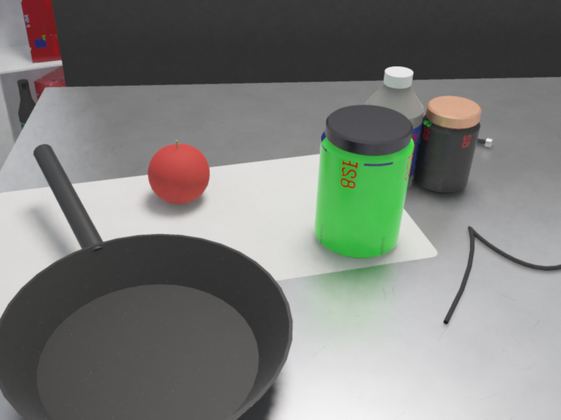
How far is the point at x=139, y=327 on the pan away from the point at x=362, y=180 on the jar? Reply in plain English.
That's roughly 244 millimetres.
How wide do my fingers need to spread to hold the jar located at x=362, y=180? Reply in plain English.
Something like 84 millimetres.
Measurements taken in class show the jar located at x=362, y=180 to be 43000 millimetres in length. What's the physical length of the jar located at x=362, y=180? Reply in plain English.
About 152 millimetres, going by the photo. Is 43000 millimetres a typo?
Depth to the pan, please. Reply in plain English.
The pan sits about 578 millimetres away.
